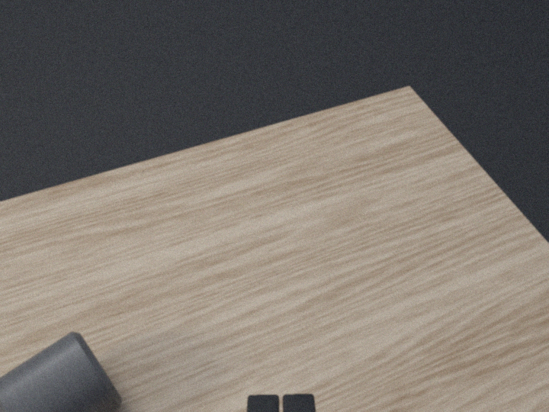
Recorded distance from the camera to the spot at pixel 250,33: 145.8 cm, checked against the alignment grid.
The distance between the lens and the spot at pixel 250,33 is 145.8 cm.
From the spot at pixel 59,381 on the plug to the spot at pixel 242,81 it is 121.4 cm.
